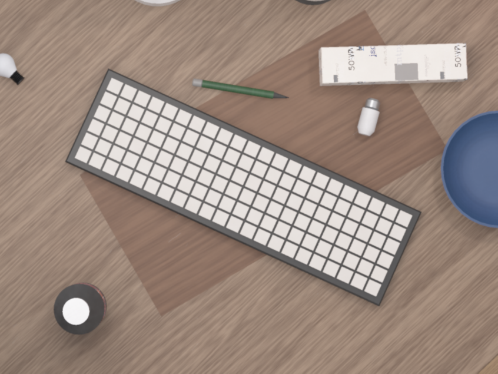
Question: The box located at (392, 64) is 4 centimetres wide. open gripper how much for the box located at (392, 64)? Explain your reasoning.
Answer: True span = 4.0 cm (given)
So the width is 4.0 cm.
